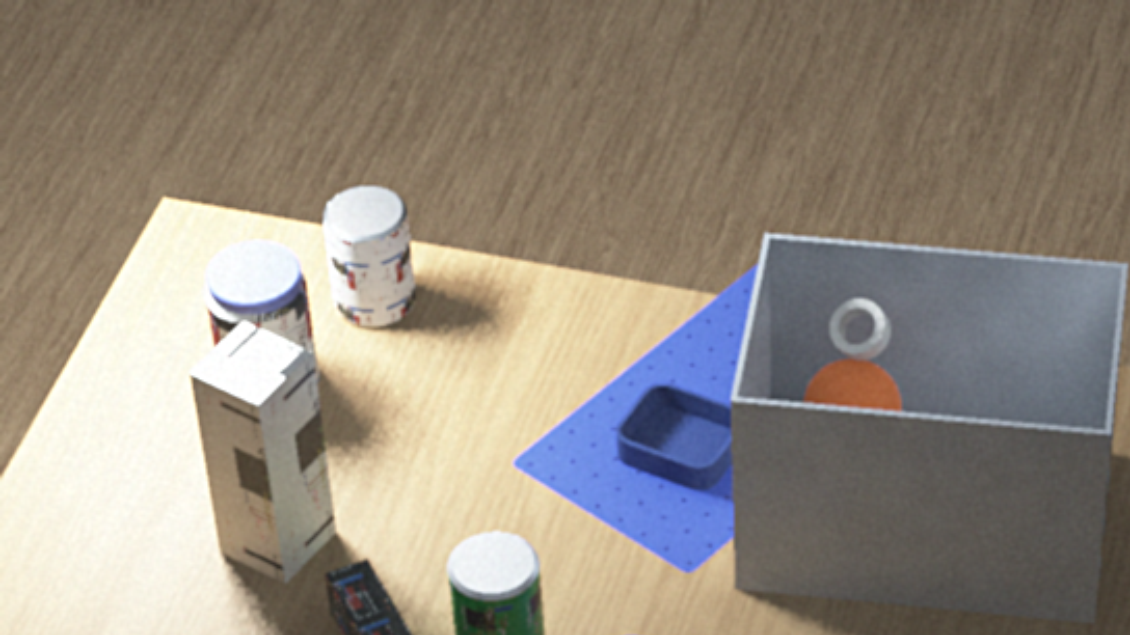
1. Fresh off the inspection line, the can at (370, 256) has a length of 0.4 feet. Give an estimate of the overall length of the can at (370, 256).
0.4 feet
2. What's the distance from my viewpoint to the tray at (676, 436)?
10 feet
